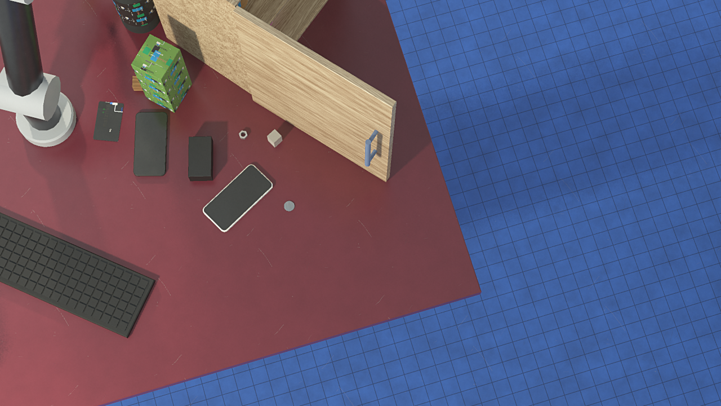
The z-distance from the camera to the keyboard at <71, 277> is 2.62 m.
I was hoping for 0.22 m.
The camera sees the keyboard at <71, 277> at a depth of 2.62 m.
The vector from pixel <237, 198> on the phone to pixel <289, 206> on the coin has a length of 0.11 m.
